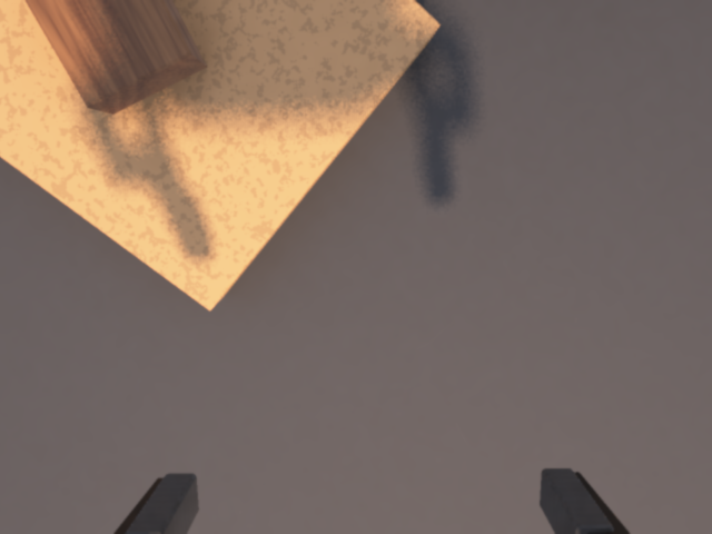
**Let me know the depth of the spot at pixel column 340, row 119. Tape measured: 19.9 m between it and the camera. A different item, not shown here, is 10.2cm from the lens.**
I think there's been a mix-up: it looks like 19.9cm, not 19.9 m.

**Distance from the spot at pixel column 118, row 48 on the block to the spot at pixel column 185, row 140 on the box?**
3.9cm

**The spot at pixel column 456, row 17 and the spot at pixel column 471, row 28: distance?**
0.8cm

